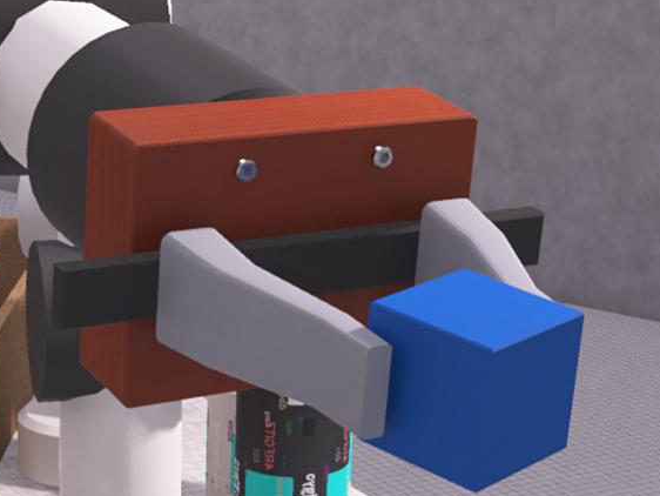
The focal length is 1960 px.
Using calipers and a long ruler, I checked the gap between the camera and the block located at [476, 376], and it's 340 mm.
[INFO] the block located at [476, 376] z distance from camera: 340 mm
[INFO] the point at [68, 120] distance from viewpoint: 443 mm
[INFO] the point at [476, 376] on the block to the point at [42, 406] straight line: 678 mm
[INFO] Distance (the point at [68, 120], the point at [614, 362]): 3299 mm
